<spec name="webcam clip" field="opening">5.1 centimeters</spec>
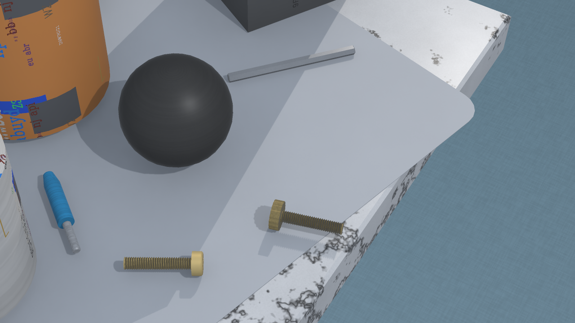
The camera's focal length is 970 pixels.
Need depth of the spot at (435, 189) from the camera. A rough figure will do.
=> ~163 centimeters.
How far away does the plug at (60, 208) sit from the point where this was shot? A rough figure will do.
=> ~46 centimeters.
